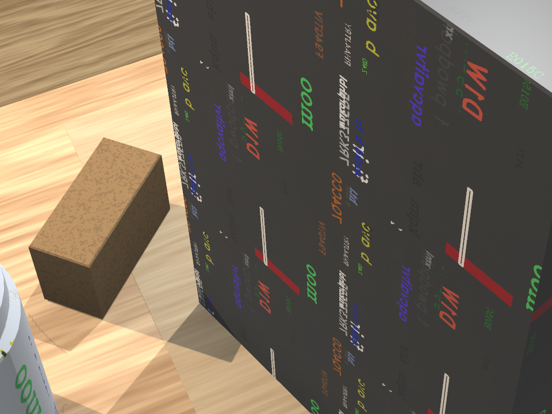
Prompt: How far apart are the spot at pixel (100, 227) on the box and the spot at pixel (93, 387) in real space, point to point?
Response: 80 mm

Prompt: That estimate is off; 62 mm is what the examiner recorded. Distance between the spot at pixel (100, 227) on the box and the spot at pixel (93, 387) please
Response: 62 mm

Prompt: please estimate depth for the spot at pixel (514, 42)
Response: 270 mm

